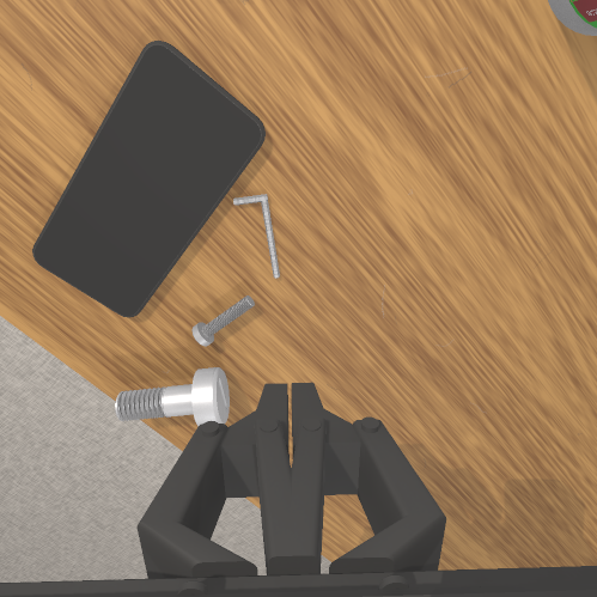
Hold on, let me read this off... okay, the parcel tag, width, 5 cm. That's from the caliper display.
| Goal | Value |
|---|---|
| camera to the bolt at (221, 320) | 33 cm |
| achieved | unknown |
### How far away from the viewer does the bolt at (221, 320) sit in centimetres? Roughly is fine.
26 cm

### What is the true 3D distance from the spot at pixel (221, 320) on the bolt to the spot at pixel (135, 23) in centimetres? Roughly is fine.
16 cm

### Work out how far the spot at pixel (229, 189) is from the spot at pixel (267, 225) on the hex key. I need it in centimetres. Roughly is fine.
3 cm

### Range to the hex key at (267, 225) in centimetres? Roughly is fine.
24 cm

